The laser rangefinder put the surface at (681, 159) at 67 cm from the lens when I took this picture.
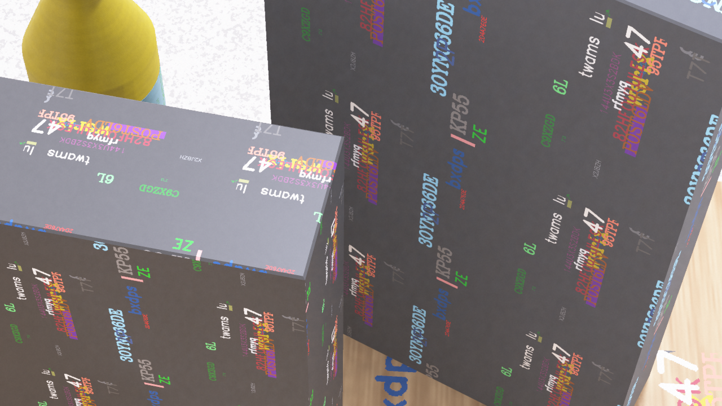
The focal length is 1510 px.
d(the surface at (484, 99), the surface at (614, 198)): 7.8 cm
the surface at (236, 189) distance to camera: 57.4 cm
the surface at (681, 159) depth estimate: 67 cm
